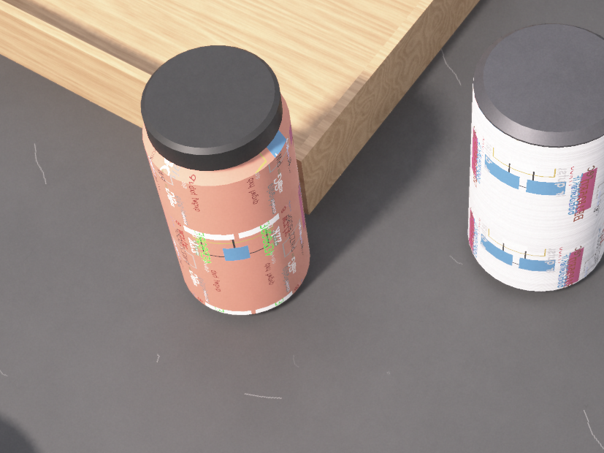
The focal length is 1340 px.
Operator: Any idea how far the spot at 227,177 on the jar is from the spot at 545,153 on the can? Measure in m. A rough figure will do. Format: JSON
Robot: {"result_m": 0.13}
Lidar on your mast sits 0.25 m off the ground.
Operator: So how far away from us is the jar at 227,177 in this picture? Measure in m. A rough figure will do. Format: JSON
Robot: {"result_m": 0.55}
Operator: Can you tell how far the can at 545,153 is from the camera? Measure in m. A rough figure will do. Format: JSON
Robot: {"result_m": 0.54}
